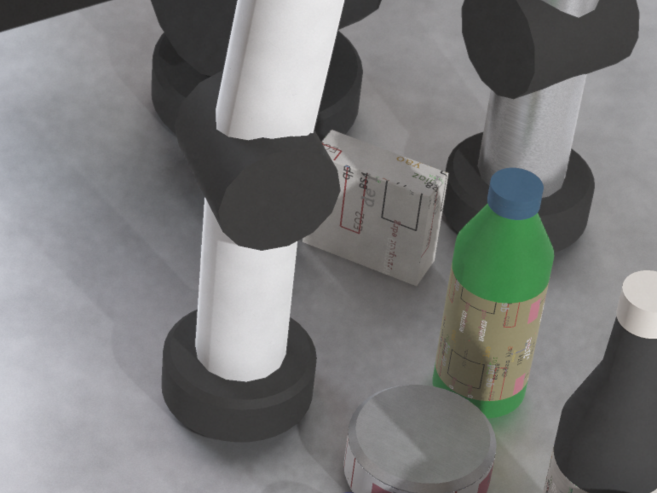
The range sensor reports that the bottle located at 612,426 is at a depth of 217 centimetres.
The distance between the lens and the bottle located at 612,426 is 217 centimetres.
